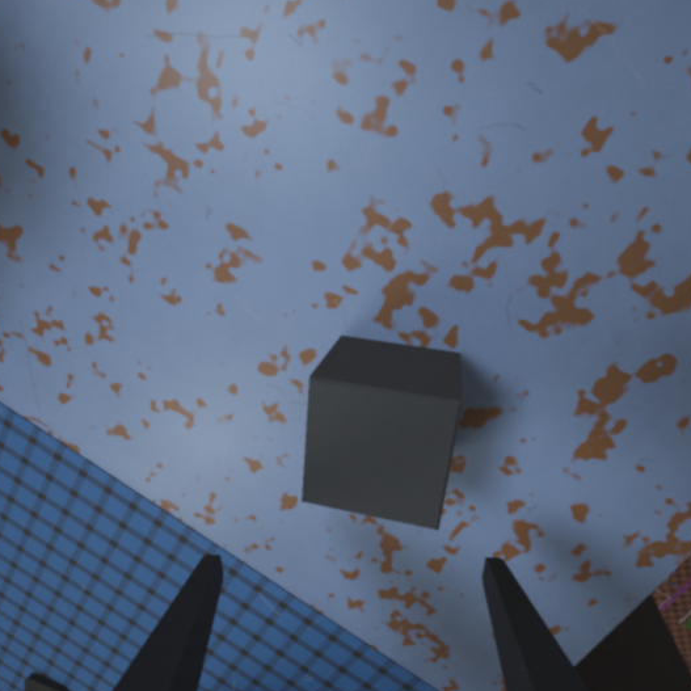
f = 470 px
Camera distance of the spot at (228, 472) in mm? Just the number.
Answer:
164
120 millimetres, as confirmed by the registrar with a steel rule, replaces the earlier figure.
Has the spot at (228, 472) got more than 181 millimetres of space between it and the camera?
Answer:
No
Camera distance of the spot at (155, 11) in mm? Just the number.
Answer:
90
